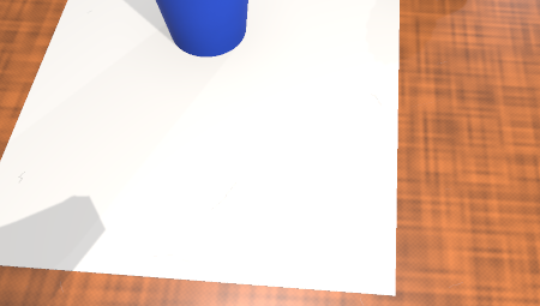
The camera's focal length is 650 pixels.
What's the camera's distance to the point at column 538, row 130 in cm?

Around 40.2 centimetres.

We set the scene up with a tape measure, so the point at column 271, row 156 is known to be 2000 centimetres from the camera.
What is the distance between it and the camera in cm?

It looks closer to 39.9 centimetres, so I'd double-check that 2000 centimetres.

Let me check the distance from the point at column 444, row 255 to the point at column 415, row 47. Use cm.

Around 15.6 centimetres.

